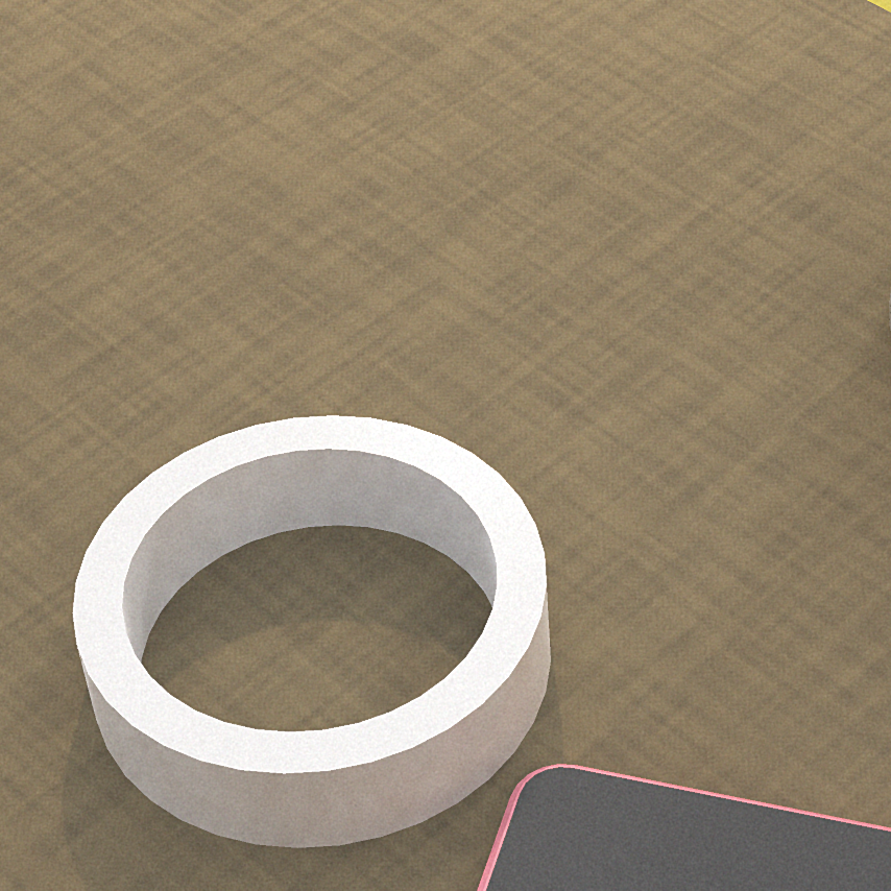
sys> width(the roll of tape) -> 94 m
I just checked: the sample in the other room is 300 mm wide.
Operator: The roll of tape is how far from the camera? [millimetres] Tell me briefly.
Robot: Somewhere near 499 mm.
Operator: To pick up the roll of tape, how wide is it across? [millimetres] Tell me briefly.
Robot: Roughly 94 mm. The 94 m figure must have the wrong number or unit.
